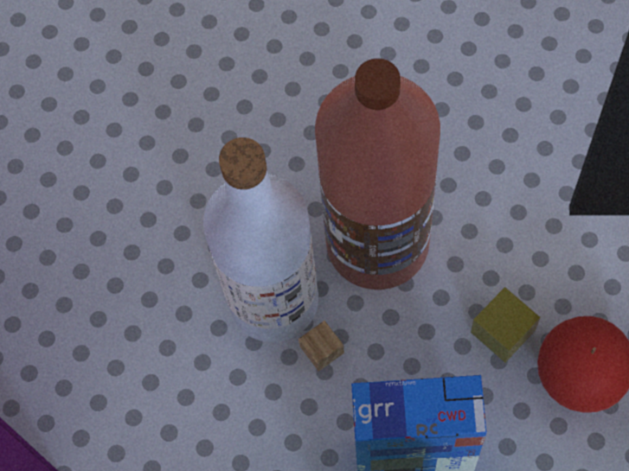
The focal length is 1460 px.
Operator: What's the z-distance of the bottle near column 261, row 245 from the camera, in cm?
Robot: roughly 102.3 cm
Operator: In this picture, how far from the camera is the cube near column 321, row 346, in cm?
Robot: roughly 118.6 cm
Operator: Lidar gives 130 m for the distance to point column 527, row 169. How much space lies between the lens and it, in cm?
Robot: That 130 m doesn't fit this picture. I'd estimate 125.9 cm.
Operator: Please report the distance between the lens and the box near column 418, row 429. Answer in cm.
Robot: roughly 99.4 cm
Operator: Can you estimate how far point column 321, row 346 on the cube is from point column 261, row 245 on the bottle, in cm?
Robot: roughly 18.7 cm
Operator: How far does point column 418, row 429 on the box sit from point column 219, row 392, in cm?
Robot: roughly 25.7 cm
